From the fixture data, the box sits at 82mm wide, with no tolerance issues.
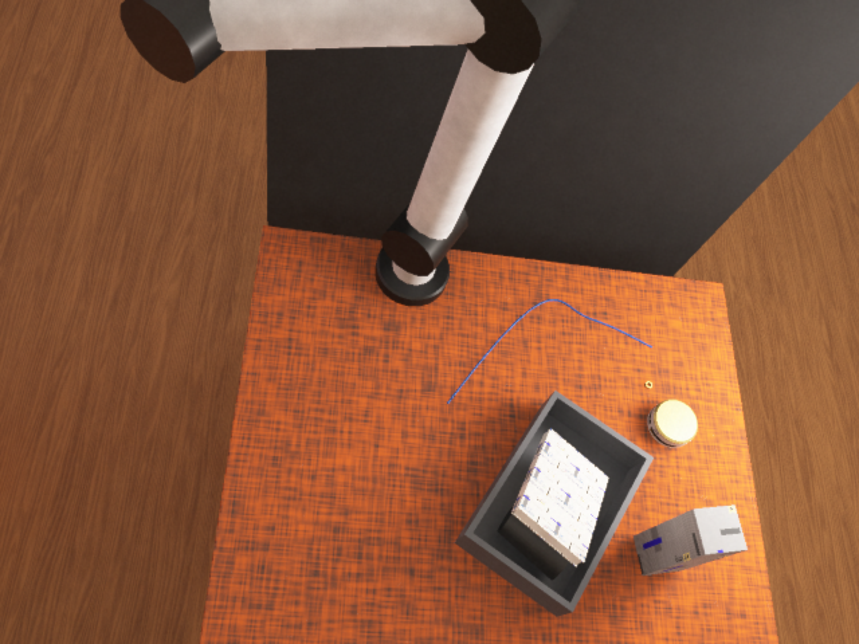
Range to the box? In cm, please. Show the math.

True span ≈ 8.2 cm (your figure)
Edges: (680, 515), (696, 565)
Span in the image = √((696 - 680)² + (565 - 515)²) = 52 px
Focal length ≈ 770 px
Depth = focal length · true span / span in the image = 770 · 8.2 / 52 = 121.4 cm
